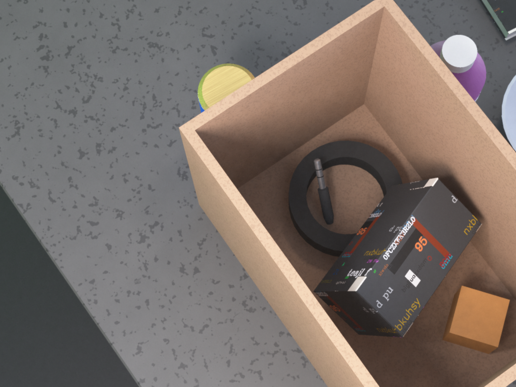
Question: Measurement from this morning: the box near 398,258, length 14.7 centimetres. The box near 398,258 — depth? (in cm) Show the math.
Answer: Physical size = 14.7 cm (given)
Opposite edges: (349, 325), (450, 191)
Size in pixels = sqrt((450 - 349)**2 + (325 - 191)**2) = 168 px
Focal length ~ 1080 px
Depth = focal length * physical size / size in pixels = 1080 * 14.7 / 168 = 94.5 cm
